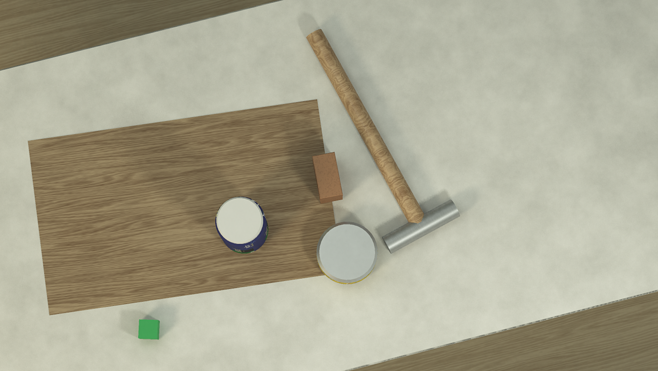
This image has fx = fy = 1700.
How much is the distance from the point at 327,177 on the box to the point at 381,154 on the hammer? I get 9 cm.
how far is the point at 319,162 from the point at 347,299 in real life ~20 cm
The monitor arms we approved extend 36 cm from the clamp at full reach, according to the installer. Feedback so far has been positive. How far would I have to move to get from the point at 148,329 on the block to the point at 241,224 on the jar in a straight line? They're about 22 cm apart.
